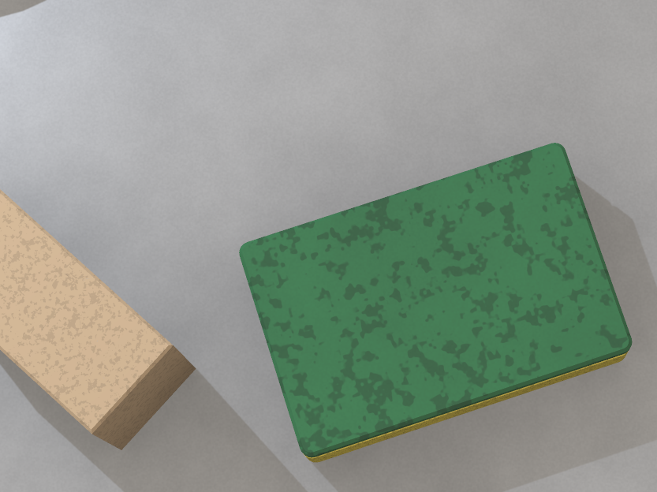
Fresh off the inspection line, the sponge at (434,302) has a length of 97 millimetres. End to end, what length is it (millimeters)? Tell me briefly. The span of the sponge at (434,302) along its longest direction is 97 millimetres.
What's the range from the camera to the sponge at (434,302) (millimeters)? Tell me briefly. Seen from the camera, the sponge at (434,302) lies at a depth of 605 millimetres.
